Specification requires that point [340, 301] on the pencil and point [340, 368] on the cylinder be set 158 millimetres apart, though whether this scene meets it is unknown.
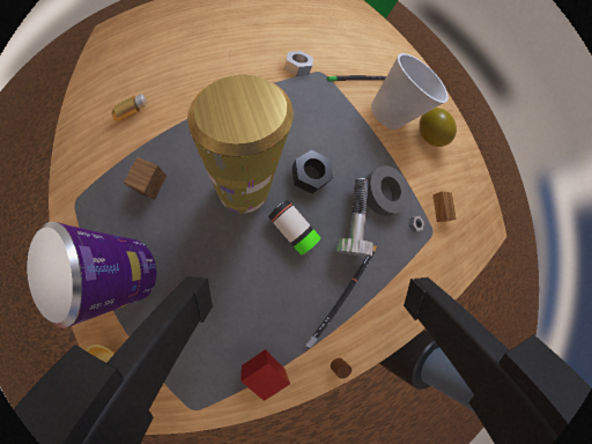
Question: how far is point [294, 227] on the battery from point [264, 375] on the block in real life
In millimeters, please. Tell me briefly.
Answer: It comes to 144 millimetres.

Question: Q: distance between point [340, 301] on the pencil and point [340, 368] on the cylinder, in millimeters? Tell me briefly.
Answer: It's about 77 millimetres.

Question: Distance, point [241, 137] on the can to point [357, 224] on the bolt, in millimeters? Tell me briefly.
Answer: About 157 millimetres apart.

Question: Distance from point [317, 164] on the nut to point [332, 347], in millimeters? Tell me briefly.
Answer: About 208 millimetres.

